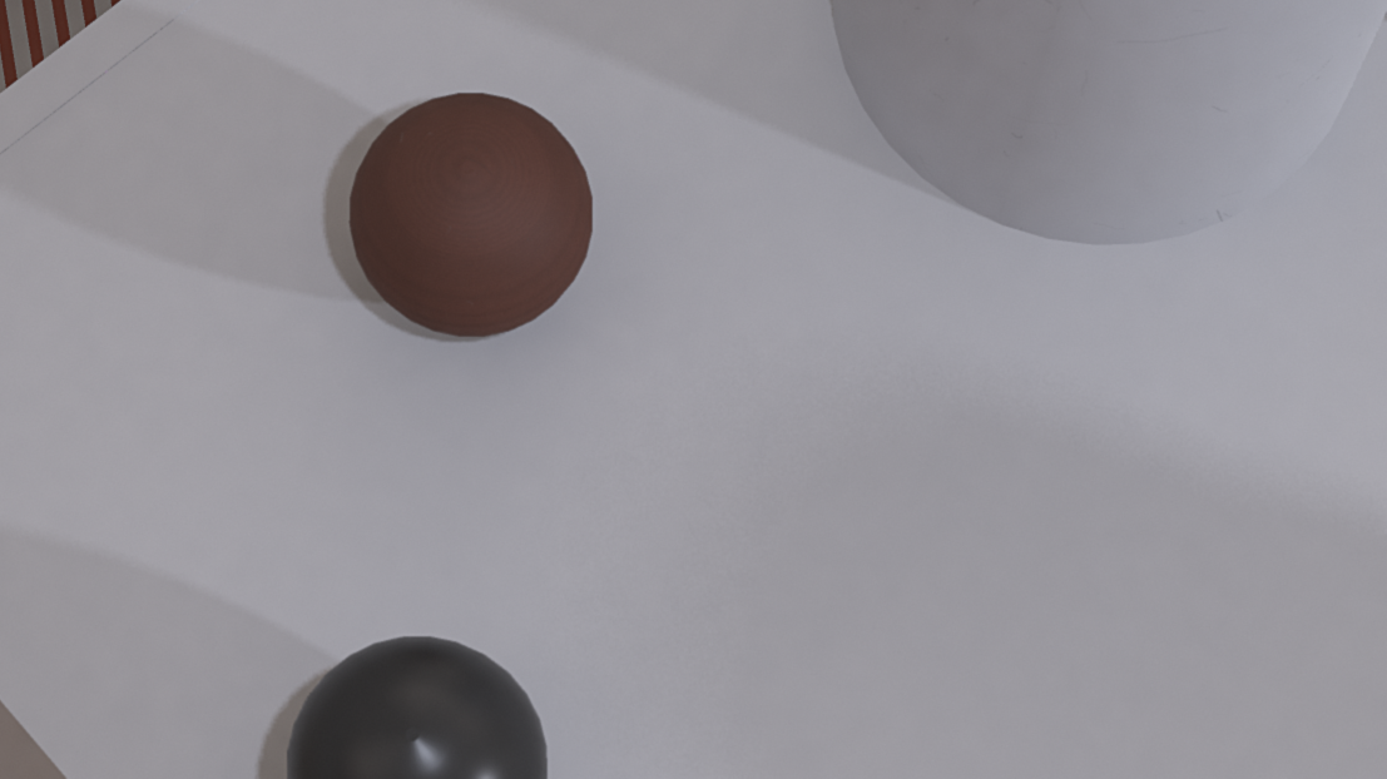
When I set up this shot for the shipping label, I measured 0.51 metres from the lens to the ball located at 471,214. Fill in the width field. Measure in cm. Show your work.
Depth = 51.0 cm (from the question)
Edges: (350, 214), (592, 214)
Apparent span = 592 - 350 = 242 px
Focal length: about 3920 px
True span = depth * apparent span / focal length = 51.0 * 242 / 3920 = 3.1 cm
